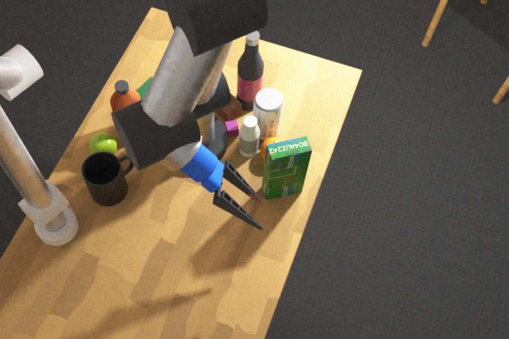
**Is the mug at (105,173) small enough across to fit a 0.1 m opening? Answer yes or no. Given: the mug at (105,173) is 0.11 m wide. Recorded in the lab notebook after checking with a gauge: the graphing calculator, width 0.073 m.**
No

